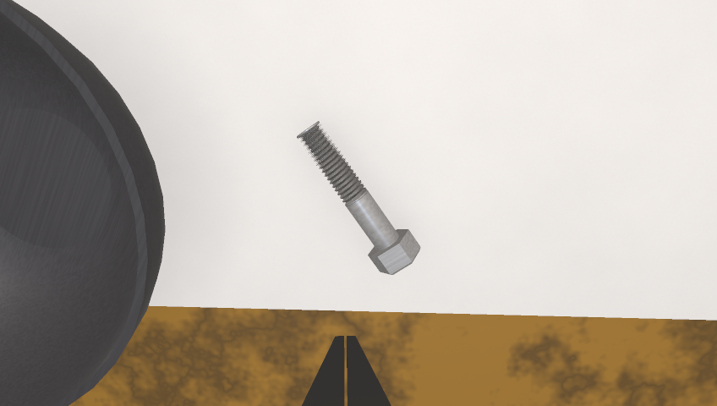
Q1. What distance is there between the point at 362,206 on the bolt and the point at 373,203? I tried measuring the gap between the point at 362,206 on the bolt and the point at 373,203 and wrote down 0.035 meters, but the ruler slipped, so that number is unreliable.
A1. 0.005 meters

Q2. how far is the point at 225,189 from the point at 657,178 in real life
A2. 0.189 meters

